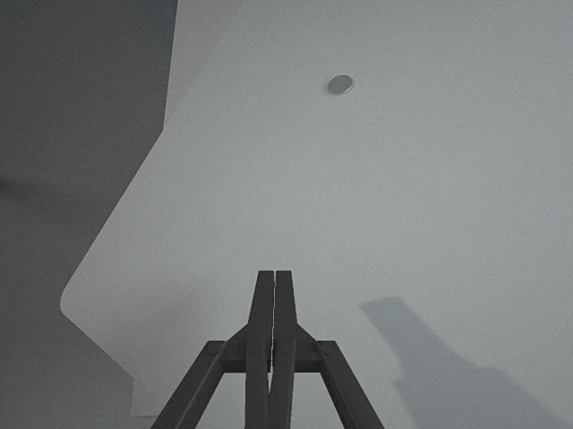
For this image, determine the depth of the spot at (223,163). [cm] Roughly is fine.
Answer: 22 centimetres.
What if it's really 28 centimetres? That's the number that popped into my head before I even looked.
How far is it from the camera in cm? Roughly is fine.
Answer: 22 centimetres.
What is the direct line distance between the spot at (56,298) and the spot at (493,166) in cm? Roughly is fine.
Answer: 178 centimetres.
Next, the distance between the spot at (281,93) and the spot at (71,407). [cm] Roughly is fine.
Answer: 149 centimetres.
